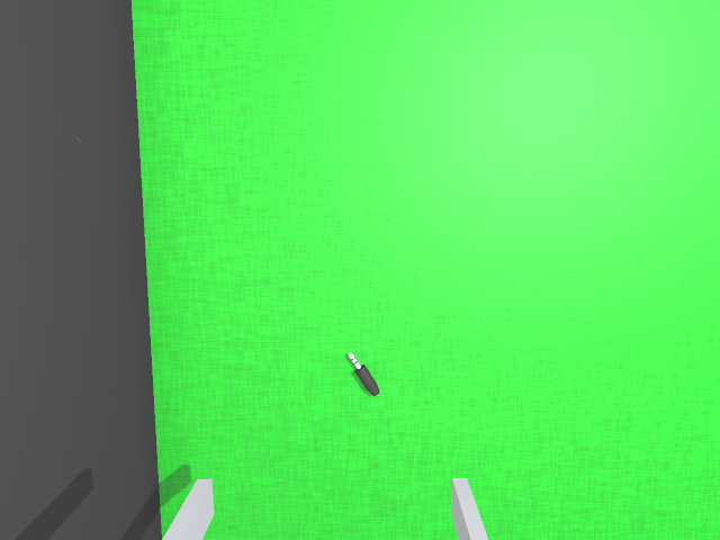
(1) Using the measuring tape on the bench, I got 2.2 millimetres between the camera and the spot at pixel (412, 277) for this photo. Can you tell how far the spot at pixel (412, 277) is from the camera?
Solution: I think there's been a mix-up: it looks like 358 millimetres, not 2.2 millimetres.
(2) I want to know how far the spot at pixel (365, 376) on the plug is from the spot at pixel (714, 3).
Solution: 367 millimetres
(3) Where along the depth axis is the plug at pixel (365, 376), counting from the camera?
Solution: 358 millimetres
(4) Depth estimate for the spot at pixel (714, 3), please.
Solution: 337 millimetres
